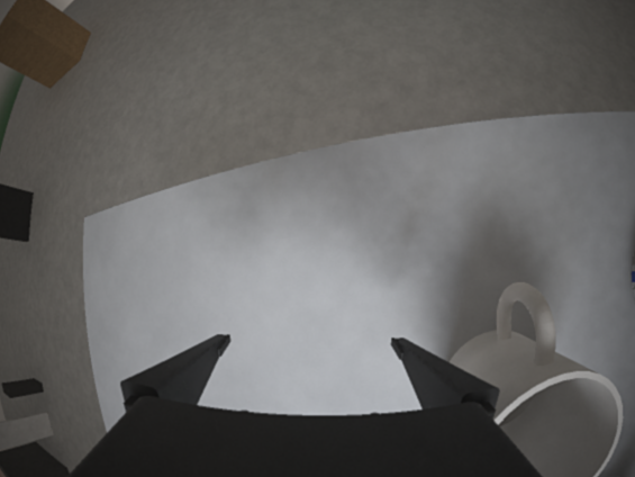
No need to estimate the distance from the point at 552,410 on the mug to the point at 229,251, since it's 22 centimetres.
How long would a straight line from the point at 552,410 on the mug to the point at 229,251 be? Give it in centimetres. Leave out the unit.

22

